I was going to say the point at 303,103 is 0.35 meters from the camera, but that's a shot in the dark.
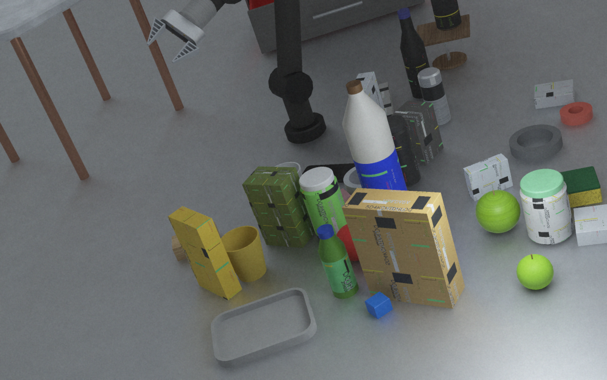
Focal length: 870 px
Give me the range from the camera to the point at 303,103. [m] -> approximately 2.18 meters
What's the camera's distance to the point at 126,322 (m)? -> approximately 1.78 meters
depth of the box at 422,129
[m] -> approximately 1.91 meters
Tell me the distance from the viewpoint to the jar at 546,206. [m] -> approximately 1.54 meters
